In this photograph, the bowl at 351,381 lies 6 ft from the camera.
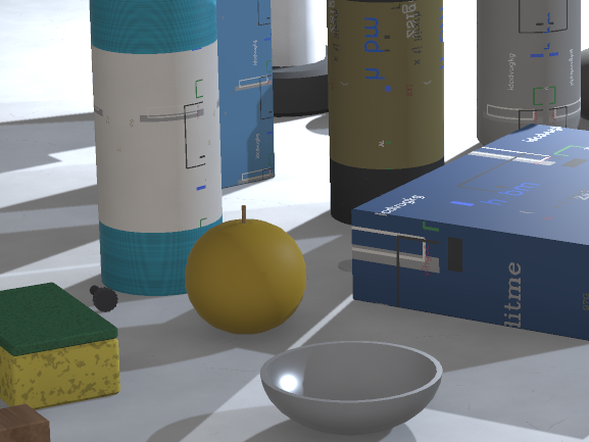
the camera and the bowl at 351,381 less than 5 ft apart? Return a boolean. False
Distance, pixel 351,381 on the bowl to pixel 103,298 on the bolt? 0.9 ft
